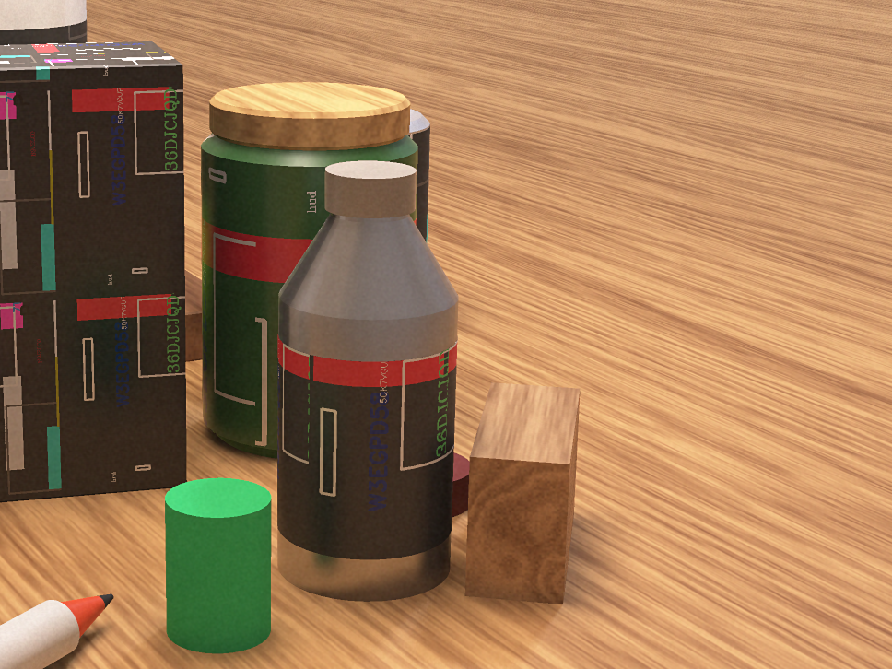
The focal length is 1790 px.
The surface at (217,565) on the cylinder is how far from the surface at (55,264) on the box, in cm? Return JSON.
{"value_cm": 15.6}

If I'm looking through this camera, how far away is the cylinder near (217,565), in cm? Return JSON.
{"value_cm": 55.1}

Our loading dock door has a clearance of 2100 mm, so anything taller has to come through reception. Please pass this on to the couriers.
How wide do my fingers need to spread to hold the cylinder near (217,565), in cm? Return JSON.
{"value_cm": 3.2}

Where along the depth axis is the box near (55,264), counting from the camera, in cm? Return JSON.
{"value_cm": 65.9}

